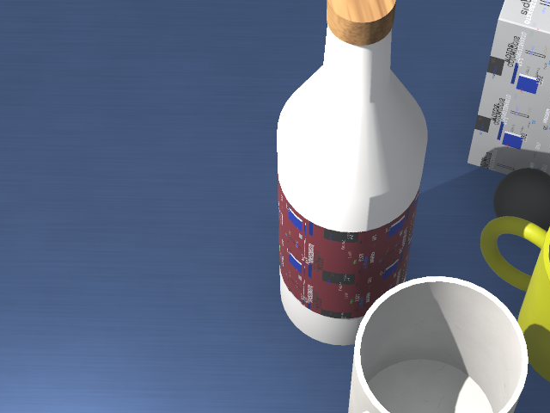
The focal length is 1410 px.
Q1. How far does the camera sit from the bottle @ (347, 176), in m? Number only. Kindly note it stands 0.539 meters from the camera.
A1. 0.539

